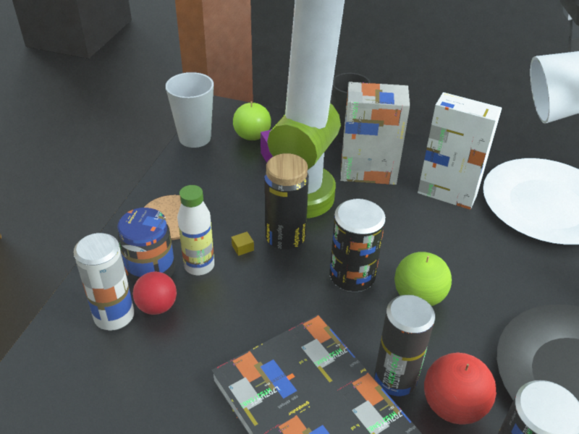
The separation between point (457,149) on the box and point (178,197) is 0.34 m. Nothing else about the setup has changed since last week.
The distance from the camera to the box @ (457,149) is 0.746 m.
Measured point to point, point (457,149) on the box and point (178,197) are 0.34 m apart.
